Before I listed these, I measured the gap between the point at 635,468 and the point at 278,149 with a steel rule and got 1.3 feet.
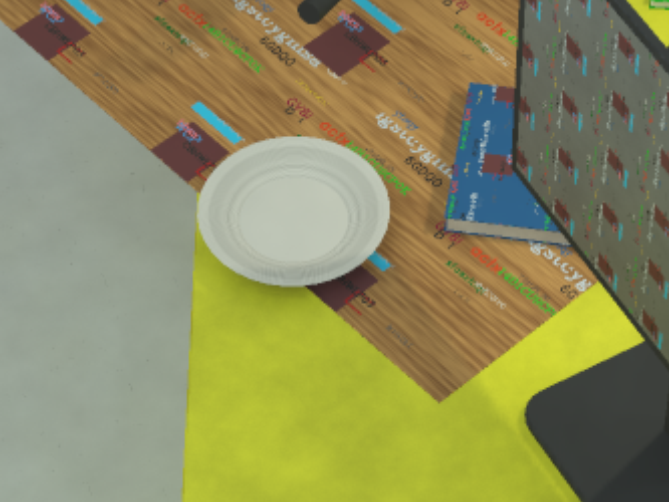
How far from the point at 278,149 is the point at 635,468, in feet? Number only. 1.3
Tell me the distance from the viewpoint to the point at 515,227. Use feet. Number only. 7.4
